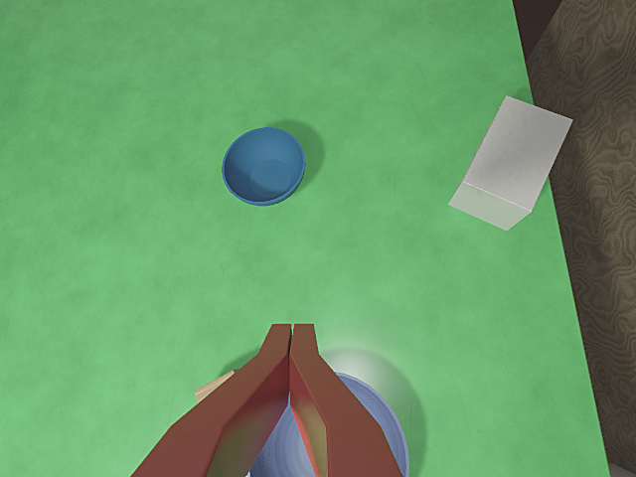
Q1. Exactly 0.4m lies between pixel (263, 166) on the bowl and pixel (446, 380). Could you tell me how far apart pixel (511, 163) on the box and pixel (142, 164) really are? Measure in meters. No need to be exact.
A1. About 0.55m.

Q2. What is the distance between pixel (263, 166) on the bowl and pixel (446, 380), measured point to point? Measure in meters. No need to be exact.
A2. 0.4m.

